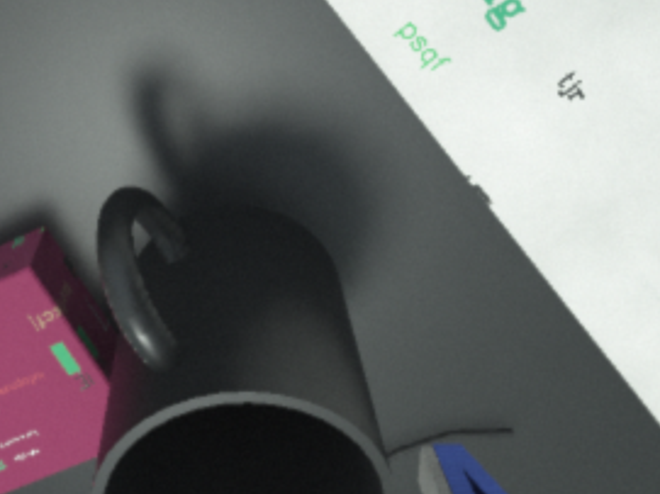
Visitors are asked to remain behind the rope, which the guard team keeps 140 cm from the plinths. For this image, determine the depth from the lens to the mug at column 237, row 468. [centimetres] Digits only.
28
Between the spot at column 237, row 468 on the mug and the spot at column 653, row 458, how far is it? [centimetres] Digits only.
18
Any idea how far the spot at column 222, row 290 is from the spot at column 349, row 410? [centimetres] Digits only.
5
